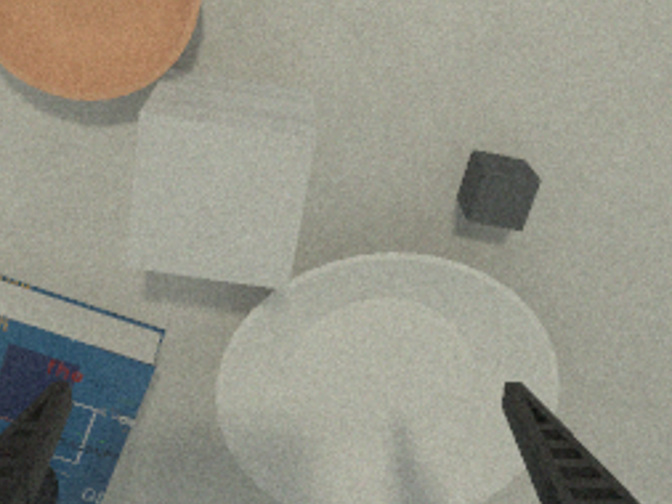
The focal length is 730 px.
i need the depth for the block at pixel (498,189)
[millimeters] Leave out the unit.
297
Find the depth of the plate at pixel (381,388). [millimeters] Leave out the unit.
367
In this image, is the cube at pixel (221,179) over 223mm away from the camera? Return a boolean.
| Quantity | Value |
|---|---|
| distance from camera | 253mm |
True
